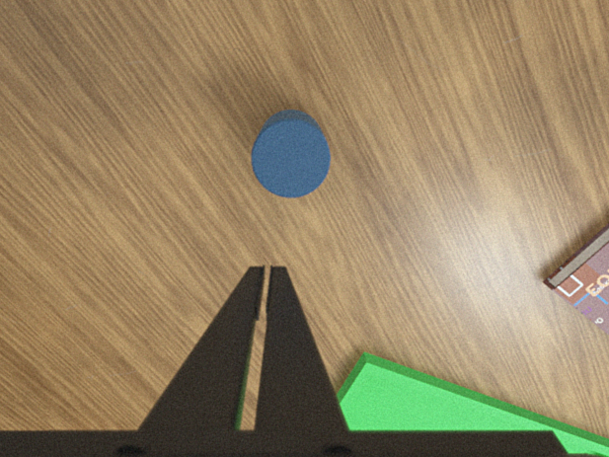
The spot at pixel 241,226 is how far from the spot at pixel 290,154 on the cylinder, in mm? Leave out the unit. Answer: 66
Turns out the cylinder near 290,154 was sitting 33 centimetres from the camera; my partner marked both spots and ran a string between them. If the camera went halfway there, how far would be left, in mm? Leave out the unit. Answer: 165
